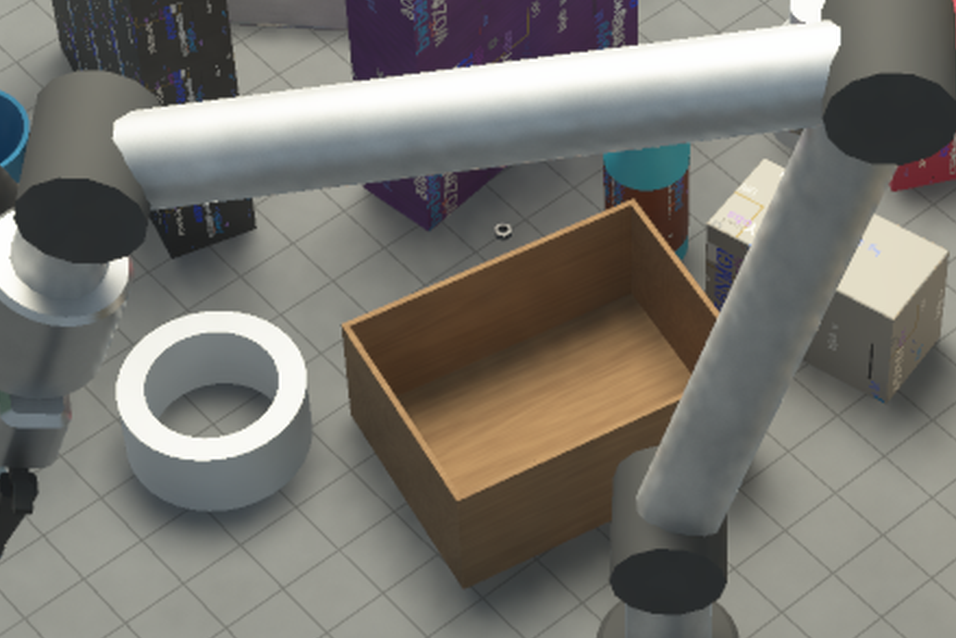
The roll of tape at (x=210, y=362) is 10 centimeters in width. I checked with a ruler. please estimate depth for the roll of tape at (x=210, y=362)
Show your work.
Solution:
Physical size = 10.0 cm (your figure)
Edges: (123, 426), (308, 395)
Size in pixels = √((308 − 123)² + (426 − 395)²) = 188 px
Focal length ≈ 3320 px
Depth = focal length × physical size ÷ size in pixels = 3320 × 10.0 ÷ 188 = 176.6 cm
